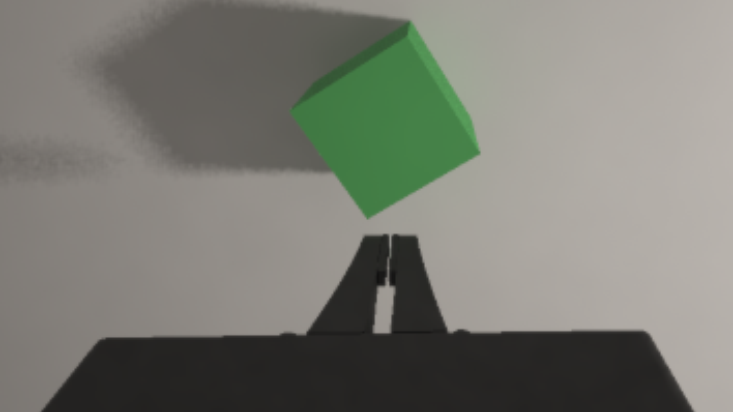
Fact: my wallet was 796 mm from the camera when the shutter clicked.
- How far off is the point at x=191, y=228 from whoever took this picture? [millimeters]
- 255 mm
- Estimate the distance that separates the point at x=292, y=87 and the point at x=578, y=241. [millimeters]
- 130 mm
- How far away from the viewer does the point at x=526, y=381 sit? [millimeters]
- 102 mm
